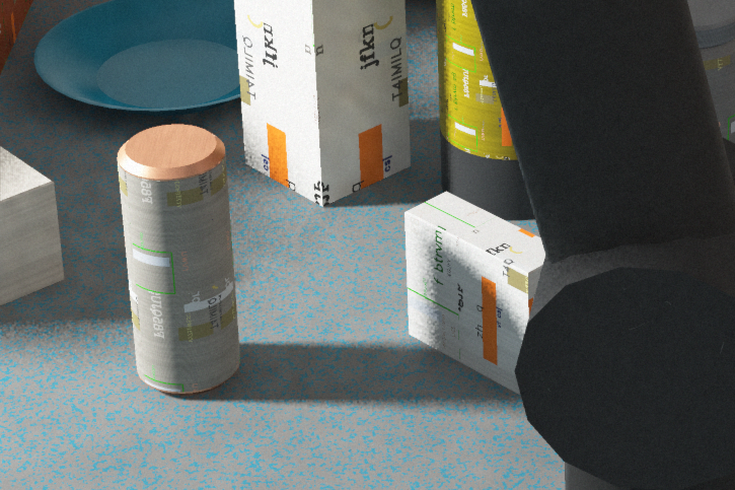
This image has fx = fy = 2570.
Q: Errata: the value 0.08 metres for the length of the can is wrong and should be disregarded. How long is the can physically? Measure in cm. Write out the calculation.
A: Distance ≈ 130.5 cm
Endpoints: (169, 124), (188, 395)
Span in the image = sqrt((188 - 169)^2 + (395 - 124)^2) = 272 px
True span = distance * span in the image / focal length = 130.5 * 272 / 2570 = 13.8 cm
